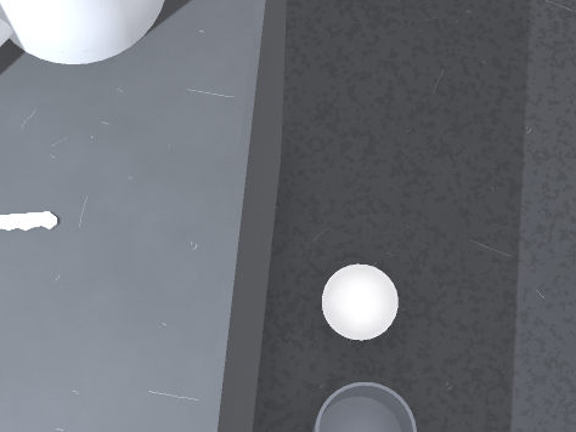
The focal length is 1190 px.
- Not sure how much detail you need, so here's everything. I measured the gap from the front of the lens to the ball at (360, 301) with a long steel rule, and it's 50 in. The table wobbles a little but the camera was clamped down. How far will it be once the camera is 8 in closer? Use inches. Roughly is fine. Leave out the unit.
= 42
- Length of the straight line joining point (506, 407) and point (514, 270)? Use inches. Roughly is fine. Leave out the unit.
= 6
